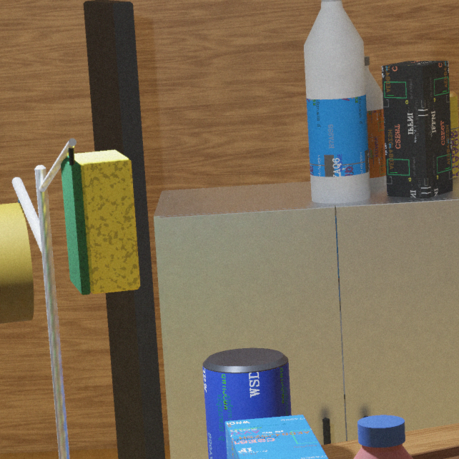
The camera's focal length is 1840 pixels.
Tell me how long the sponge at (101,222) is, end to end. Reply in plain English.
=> Around 9.2 cm, longest side.
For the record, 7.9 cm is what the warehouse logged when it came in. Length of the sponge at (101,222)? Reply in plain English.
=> It's 7.9 cm long.
